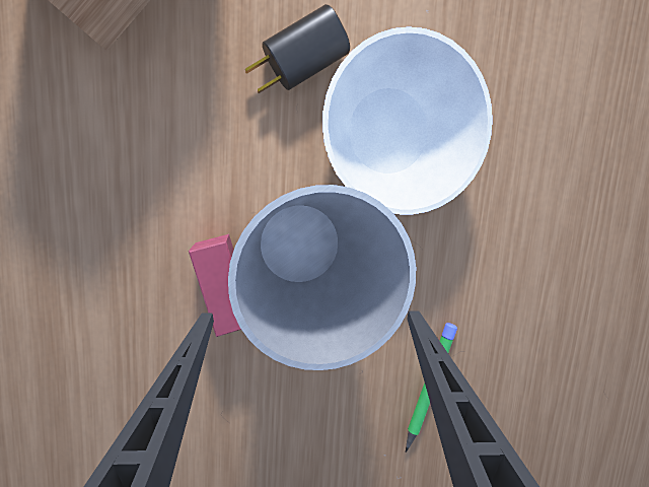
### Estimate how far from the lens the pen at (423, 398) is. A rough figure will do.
0.29 meters.

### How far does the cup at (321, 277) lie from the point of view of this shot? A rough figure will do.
0.25 meters.

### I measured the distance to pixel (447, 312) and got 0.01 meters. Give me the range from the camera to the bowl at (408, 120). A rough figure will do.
0.25 meters.

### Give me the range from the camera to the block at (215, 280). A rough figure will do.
0.22 meters.

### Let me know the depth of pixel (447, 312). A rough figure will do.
0.01 meters can't be right. It looks like about 0.29 meters.

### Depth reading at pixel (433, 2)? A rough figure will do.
0.25 meters.

